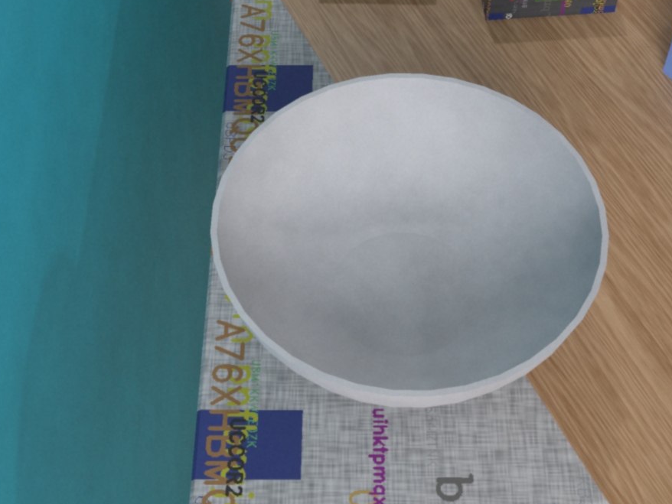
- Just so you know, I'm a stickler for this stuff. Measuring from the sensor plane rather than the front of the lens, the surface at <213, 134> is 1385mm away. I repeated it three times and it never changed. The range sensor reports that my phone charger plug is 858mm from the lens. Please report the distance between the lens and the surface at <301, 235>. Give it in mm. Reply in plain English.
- Depth: 620mm.
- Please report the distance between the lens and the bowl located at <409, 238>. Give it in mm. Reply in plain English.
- That's 631mm.
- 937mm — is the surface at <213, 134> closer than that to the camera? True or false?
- false
